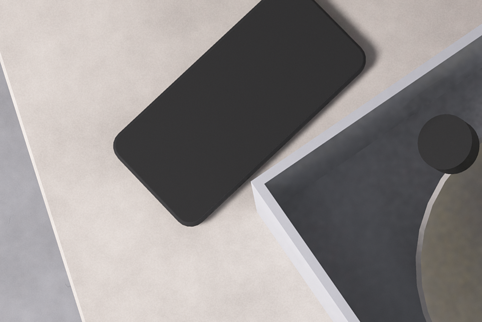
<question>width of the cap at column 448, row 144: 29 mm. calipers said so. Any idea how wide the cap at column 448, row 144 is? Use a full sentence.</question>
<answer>The span of the cap at column 448, row 144 from edge to edge is 29 mm.</answer>
